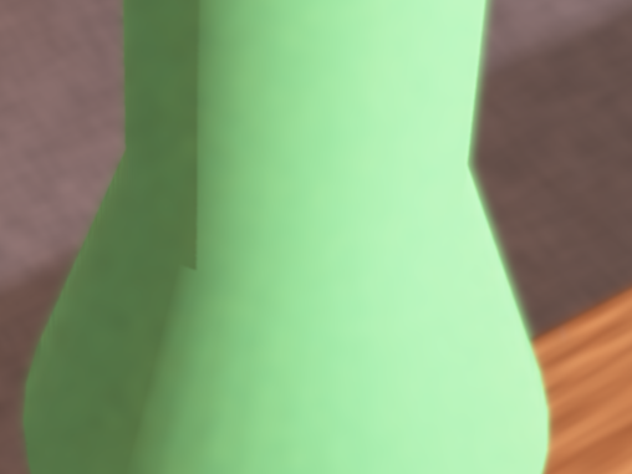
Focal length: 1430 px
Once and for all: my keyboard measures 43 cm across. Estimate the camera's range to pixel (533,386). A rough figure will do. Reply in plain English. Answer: It's about 16 cm away.
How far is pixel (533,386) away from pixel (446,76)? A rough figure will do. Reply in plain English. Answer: That's roughly 5 cm.
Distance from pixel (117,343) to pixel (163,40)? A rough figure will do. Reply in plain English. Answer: Estimated: 4 cm.
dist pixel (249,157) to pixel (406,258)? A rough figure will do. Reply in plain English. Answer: They're about 2 cm apart.
